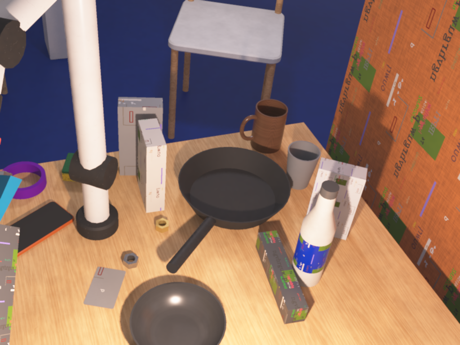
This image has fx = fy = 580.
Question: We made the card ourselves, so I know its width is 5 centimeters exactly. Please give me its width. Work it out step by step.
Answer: Actual span = 5.0 cm, as given
No estimate is needed, so the answer is 5.0 cm.
